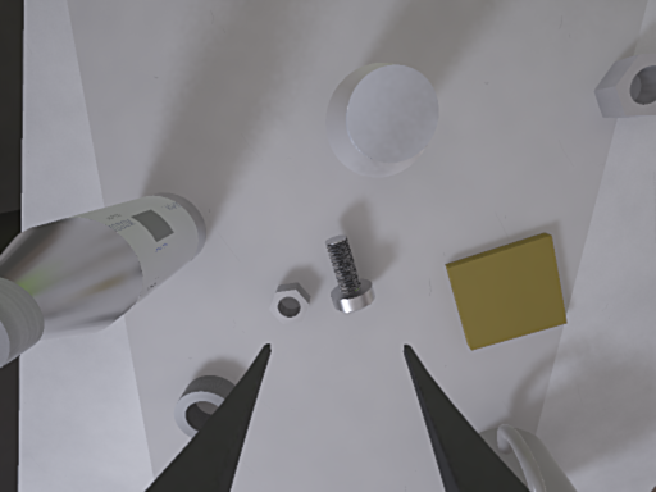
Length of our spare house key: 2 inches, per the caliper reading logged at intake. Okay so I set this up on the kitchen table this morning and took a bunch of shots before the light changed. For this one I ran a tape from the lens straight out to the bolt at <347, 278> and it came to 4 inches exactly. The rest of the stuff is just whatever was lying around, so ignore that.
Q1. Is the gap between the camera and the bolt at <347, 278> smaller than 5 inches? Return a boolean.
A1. True

